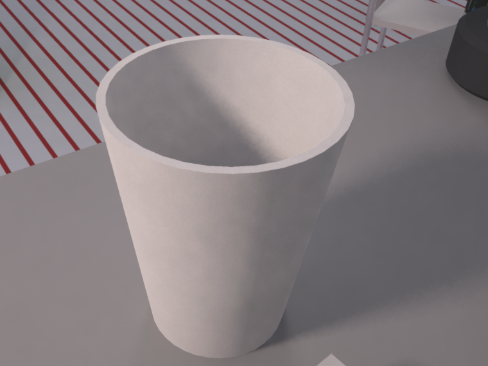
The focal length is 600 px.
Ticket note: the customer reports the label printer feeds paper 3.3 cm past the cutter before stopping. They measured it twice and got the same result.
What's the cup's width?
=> 7.1 cm.
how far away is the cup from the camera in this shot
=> 17.3 cm.
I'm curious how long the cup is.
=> 11 cm.
